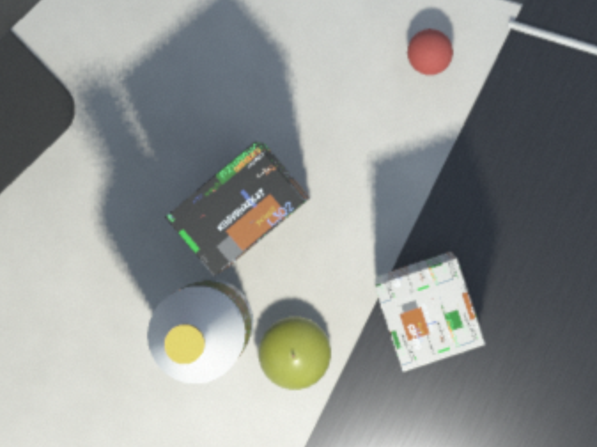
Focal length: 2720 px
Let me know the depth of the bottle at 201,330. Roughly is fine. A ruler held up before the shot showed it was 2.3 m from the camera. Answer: 2.3 m.
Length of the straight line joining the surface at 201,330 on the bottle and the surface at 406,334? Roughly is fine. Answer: Approximately 0.2 m.
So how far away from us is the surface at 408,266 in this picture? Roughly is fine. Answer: Approximately 2.6 m.
